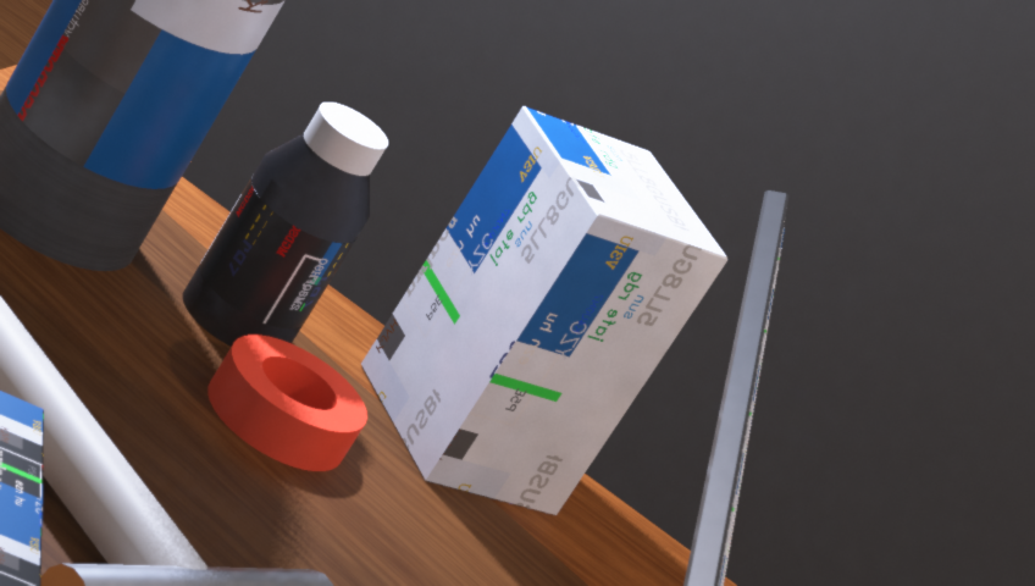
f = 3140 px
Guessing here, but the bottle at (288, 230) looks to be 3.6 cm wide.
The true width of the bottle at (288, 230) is 4.7 cm.
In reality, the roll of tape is 5.6 cm wide.
